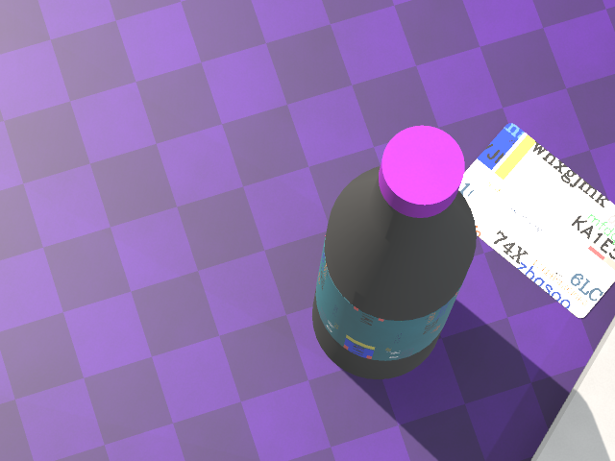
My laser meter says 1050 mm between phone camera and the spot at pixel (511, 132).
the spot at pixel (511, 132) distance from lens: 1050 mm
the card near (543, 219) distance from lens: 1039 mm
